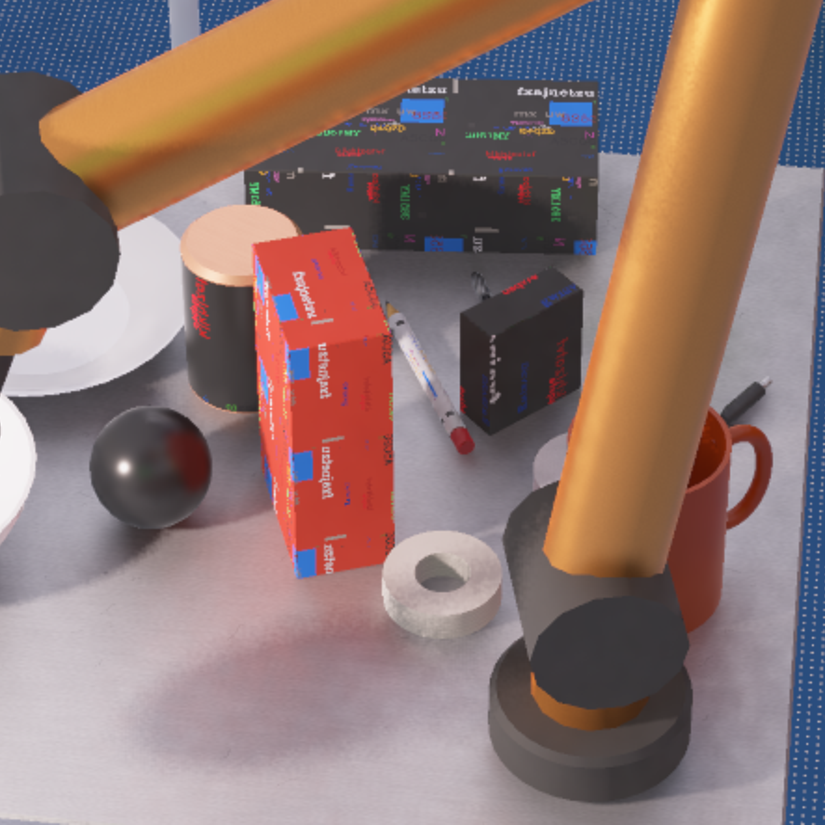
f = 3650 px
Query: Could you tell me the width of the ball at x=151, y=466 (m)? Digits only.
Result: 0.07
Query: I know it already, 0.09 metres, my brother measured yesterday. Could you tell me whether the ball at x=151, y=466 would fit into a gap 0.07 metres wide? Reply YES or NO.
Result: NO
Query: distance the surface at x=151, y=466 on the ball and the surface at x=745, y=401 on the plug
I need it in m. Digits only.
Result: 0.48
